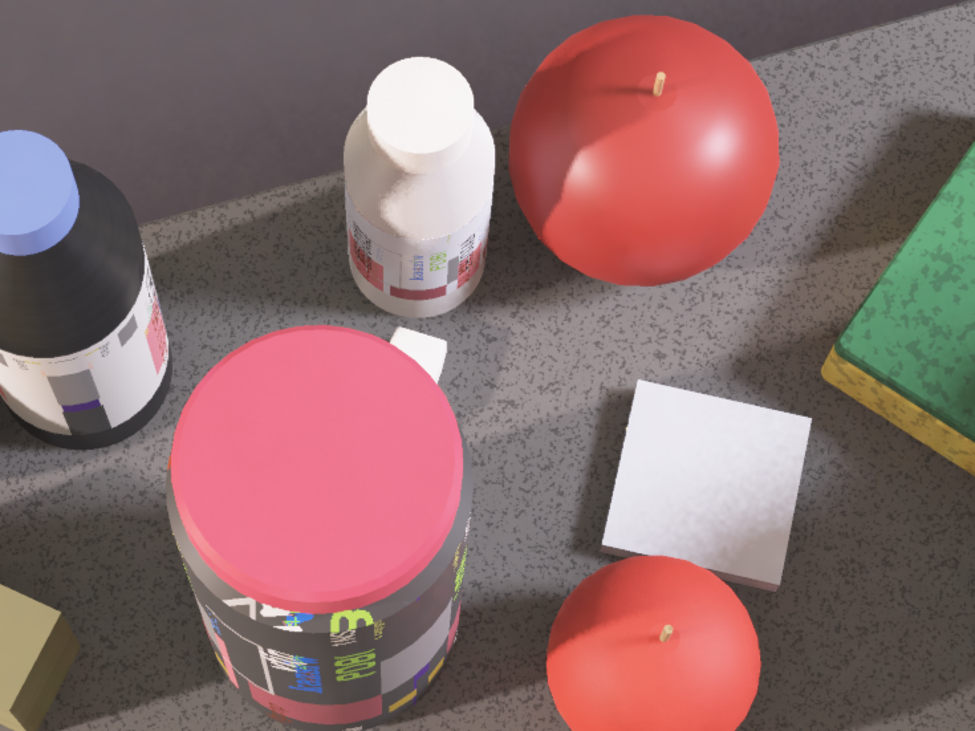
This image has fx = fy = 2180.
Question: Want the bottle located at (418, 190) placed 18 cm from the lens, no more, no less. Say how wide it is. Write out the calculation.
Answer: Depth: about 63.6 cm
Edge pixels: (345, 187), (492, 187)
Apparent size = 492 - 345 = 147 px
True size = depth * apparent size / focal length = 63.6 * 147 / 2180 = 4.3 cm
